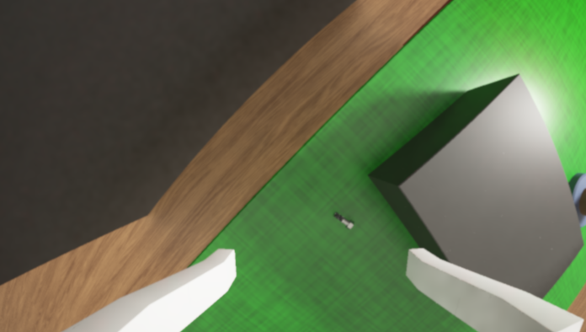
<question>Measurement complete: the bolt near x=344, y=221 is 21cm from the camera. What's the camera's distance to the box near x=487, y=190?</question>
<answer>14.2cm</answer>
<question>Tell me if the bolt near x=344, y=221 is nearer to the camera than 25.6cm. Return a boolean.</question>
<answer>true</answer>
